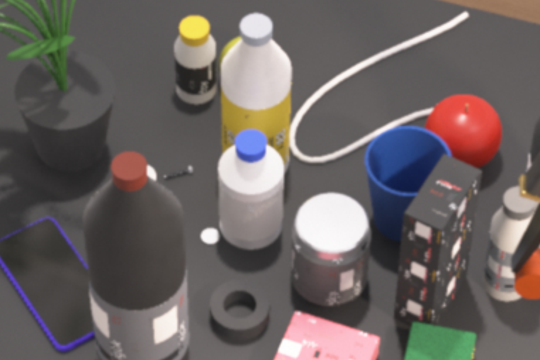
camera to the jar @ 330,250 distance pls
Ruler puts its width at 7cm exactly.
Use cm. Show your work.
Physical size = 7.0 cm (given)
Endpoints: (293, 247), (369, 251)
Size in the image = √((369 - 293)² + (251 - 247)²) = 76 px
Focal length ≈ 2160 px
Distance = focal length × physical size / size in the image = 2160 × 7.0 / 76 = 198.9 cm
